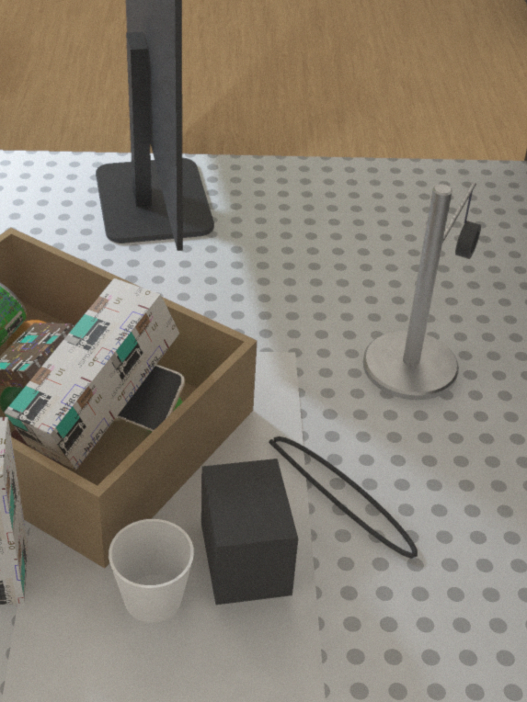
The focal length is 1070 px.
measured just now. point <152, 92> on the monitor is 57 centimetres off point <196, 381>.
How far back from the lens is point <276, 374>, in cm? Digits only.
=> 184
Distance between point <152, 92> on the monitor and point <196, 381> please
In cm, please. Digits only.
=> 57
